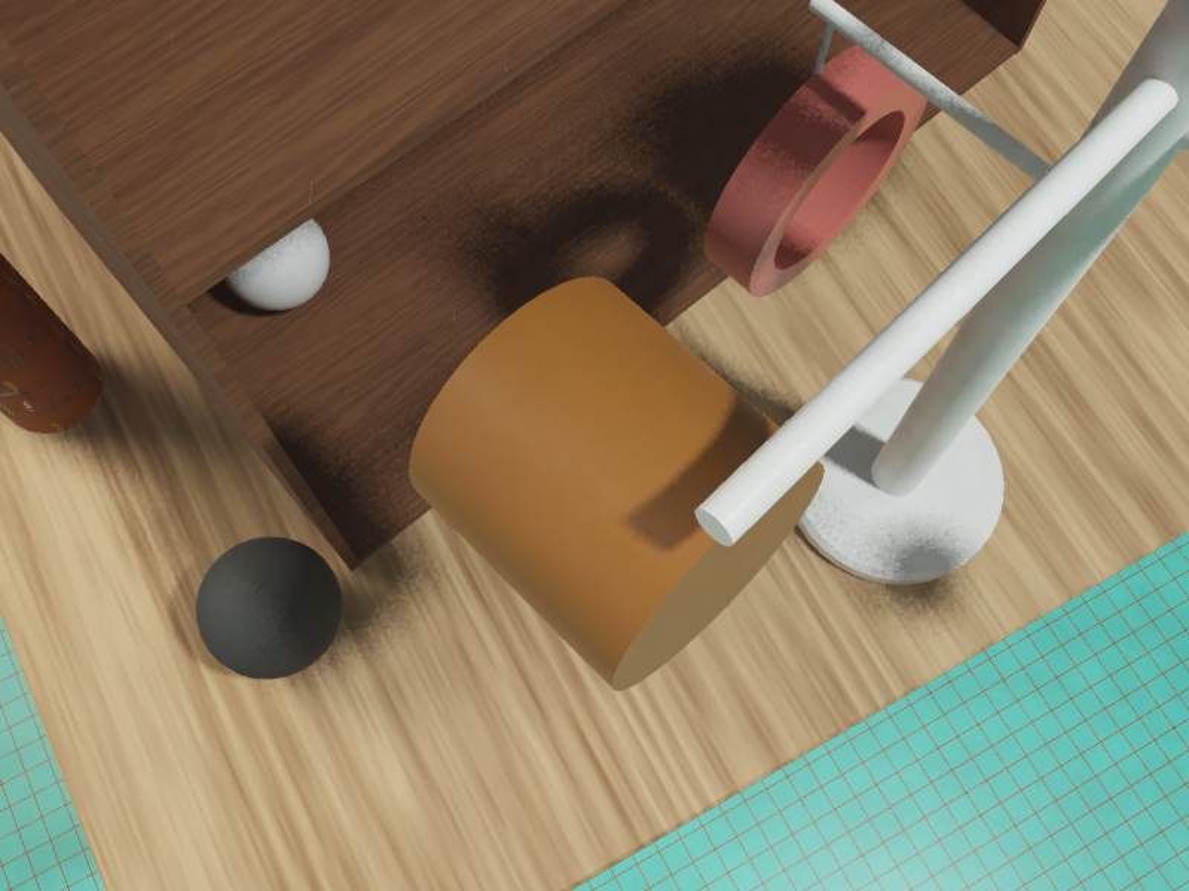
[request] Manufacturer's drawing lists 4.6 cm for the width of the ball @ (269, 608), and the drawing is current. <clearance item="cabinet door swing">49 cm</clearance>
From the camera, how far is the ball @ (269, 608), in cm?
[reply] 38.5
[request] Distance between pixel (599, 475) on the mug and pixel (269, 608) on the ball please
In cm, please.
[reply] 21.1
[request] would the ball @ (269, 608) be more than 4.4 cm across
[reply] Yes.
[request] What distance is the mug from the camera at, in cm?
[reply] 20.8
